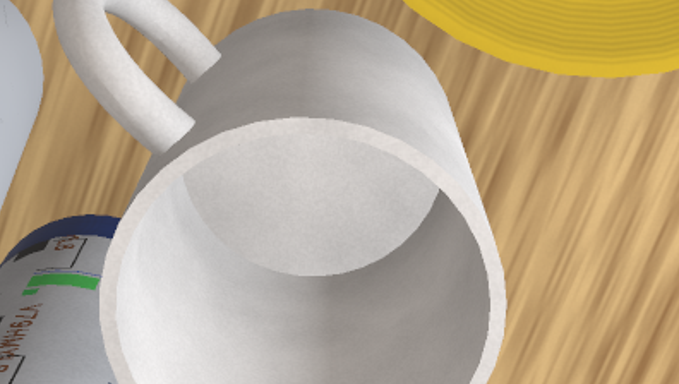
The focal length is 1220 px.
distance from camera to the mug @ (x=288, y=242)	32.6 cm
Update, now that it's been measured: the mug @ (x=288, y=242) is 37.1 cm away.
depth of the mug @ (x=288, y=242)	37.1 cm
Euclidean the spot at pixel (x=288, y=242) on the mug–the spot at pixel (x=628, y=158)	10.6 cm
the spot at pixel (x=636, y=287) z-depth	38.2 cm
